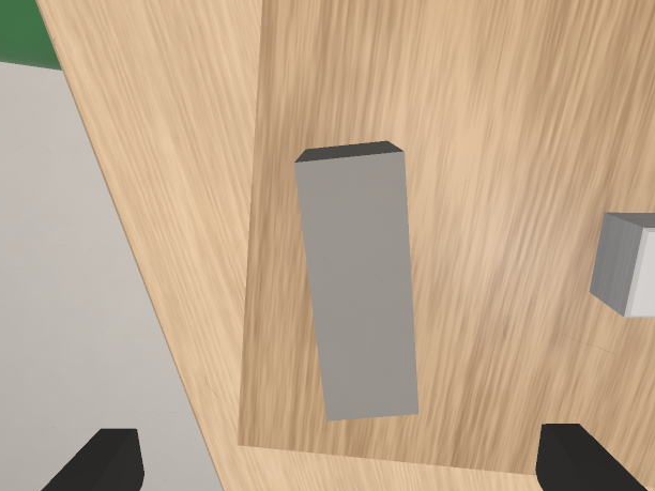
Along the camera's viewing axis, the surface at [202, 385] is 226 mm out.
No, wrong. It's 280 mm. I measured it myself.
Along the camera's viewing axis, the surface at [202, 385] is 280 mm out.
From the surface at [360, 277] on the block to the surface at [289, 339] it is 98 mm.
